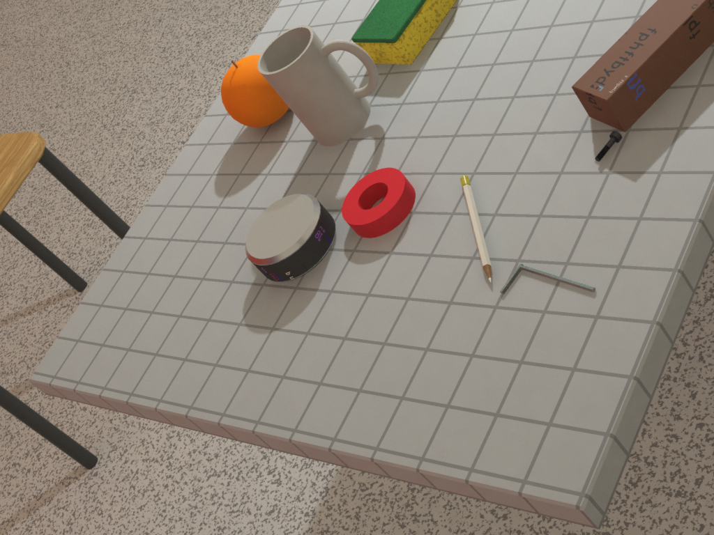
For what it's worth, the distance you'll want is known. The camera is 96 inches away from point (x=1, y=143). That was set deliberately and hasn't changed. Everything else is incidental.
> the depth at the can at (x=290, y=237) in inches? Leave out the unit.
49
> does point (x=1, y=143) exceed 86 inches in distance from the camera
yes
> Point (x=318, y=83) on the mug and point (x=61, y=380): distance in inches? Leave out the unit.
19
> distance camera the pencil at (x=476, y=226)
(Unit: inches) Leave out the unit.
45
